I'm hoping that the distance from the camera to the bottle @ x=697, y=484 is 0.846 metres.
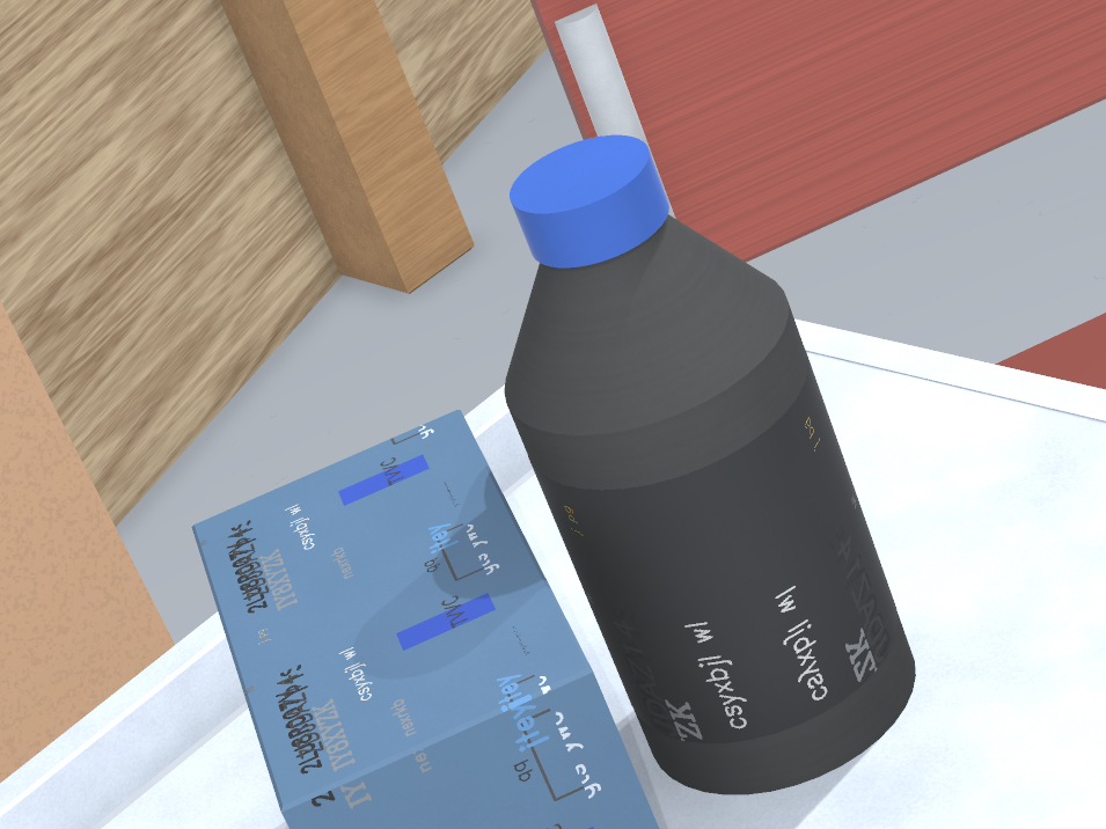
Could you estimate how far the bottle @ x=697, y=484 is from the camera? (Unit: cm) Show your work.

Physical size ≈ 14.8 cm
Endpoints: (564, 146), (817, 777)
Size in pixels = √((817 − 564)² + (777 − 146)²) = 680 px
Focal length ≈ 3160 px
Depth = focal length × physical size ÷ size in pixels = 3160 × 14.8 ÷ 680 = 68.8 cm
